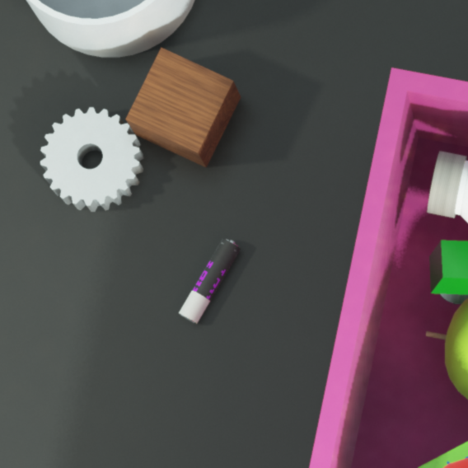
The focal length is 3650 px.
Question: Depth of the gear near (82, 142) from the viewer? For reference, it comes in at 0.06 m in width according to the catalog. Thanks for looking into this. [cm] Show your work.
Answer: Actual span ≈ 6.0 cm (from the question)
Endpoints: (53, 191), (130, 128)
Span in pixels = √((130 - 53)² + (191 - 128)²) = 99 px
Distance = focal length · actual span / span in pixels = 3650 · 6.0 / 99 = 221.2 cm
